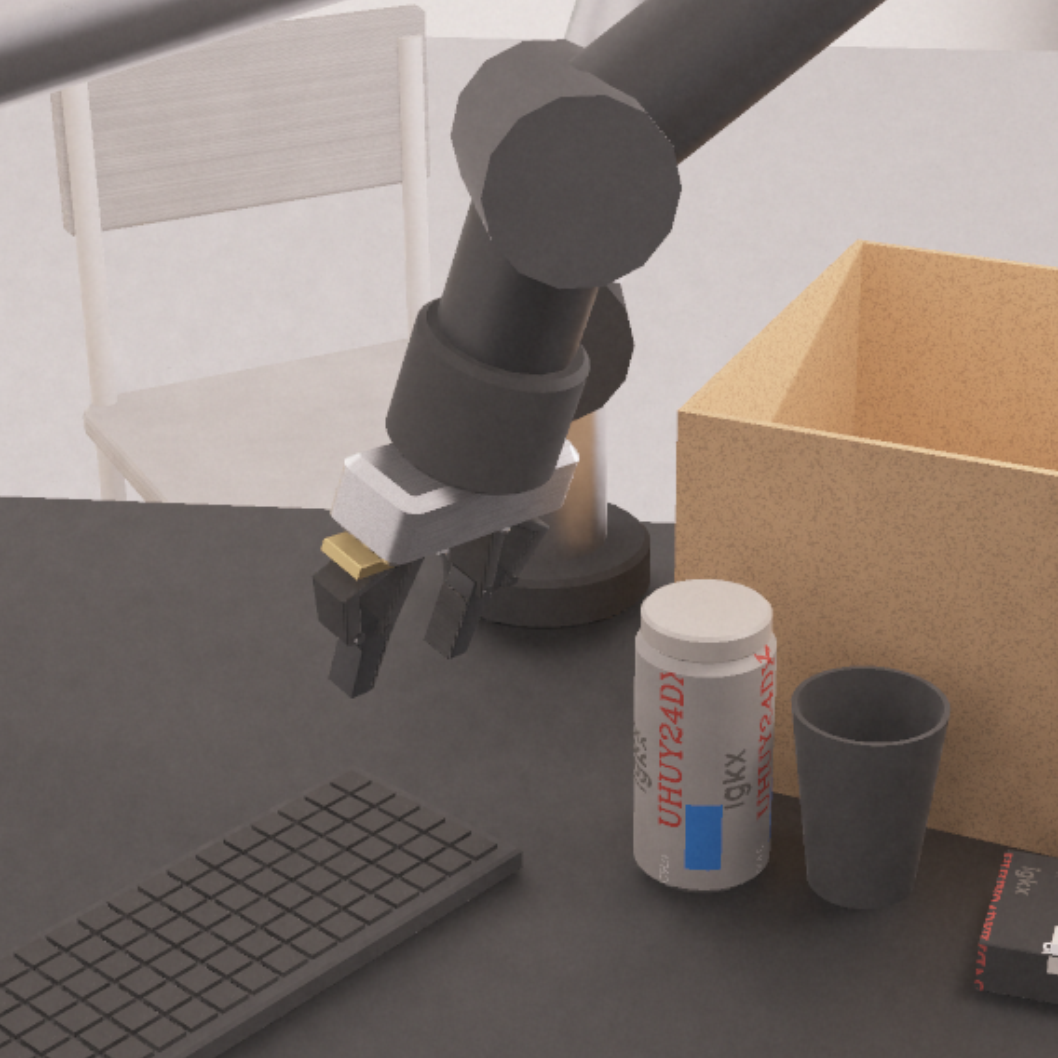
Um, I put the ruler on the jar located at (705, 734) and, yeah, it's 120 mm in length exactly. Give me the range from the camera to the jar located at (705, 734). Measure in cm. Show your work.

Real size = 12.0 cm (as stated)
Edges: (701, 891), (707, 580)
Size in pixels = sqrt((707 - 701)^2 + (891 - 580)^2) = 311 px
Focal length ≈ 2400 px
Depth = focal length * real size / size in pixels = 2400 * 12.0 / 311 = 92.6 cm
